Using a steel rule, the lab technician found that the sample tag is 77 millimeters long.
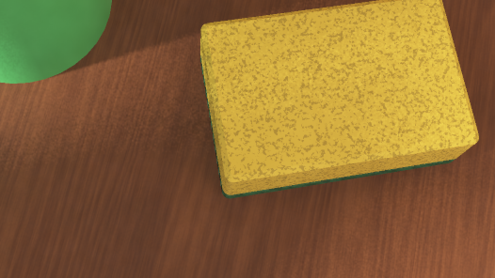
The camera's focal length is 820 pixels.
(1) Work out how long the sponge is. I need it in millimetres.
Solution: Roughly 92 millimeters.
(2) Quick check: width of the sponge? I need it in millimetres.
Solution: It's about 63 millimeters across.
